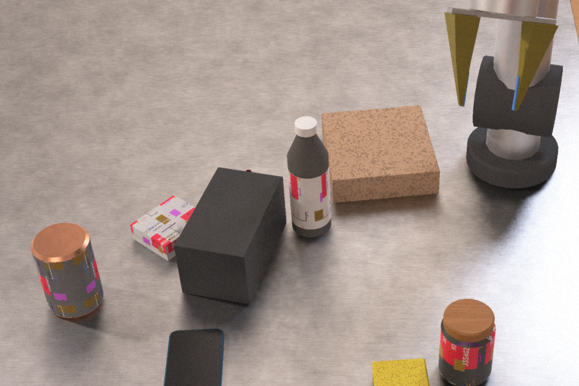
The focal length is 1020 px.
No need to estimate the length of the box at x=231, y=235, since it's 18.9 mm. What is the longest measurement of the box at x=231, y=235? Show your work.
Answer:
18.9 mm can't be right, so I'll go by the picture.
Depth ≈ 139.9 cm
Edge pixels: (202, 296), (257, 173)
Span in pixels = √((257 − 202)² + (296 − 173)²) = 135 px
True span = depth × span in pixels ÷ focal length = 139.9 × 135 ÷ 1020 = 18.5 cm
